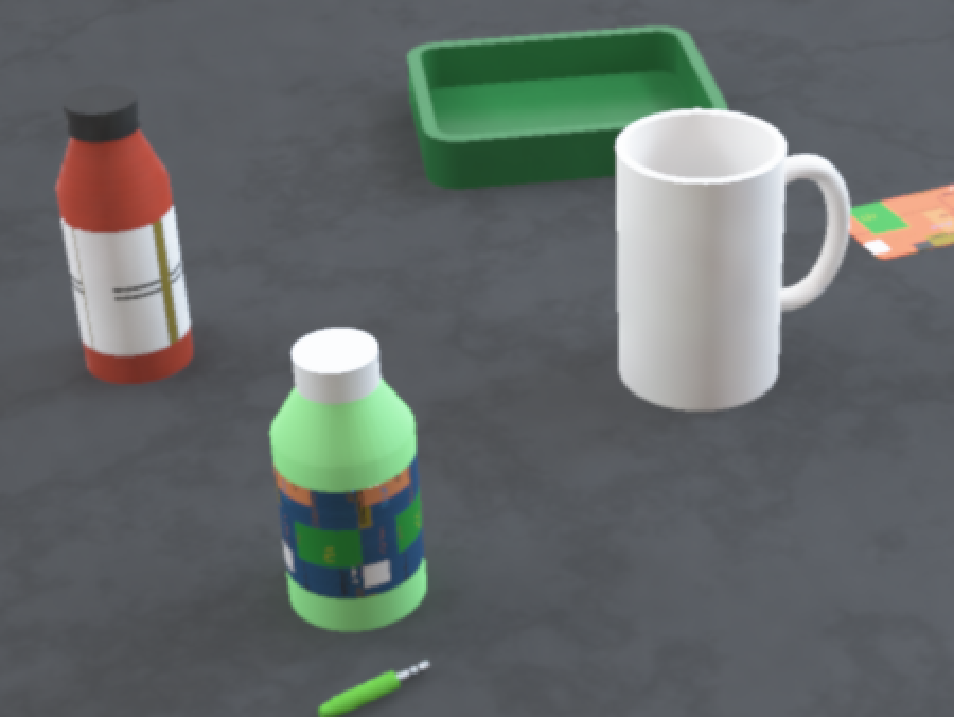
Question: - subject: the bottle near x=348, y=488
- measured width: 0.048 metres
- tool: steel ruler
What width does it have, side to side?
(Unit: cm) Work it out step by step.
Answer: Physical span = 4.8 cm (as stated)
Answer: 4.8 cm
